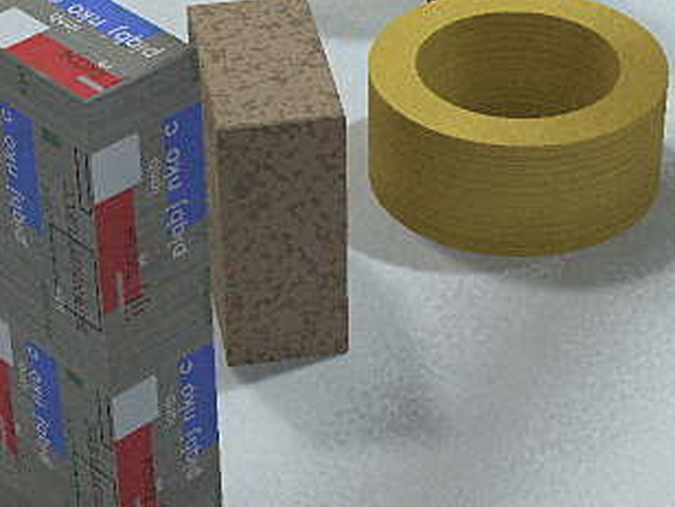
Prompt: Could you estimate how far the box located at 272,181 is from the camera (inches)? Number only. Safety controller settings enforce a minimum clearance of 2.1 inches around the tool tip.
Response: 28.6

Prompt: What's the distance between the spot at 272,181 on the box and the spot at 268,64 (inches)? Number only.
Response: 1.6

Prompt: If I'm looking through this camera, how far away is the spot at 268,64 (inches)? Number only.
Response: 29.2

